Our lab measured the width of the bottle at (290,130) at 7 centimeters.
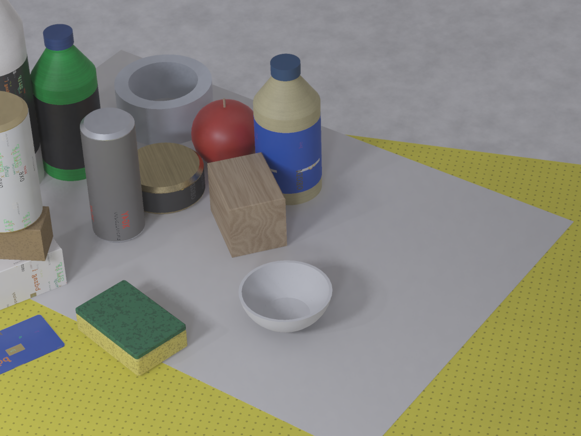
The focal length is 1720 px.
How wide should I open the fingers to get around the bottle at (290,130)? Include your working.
True span = 7.0 cm (given)
There's nothing to calculate: the width is 7.0 cm.
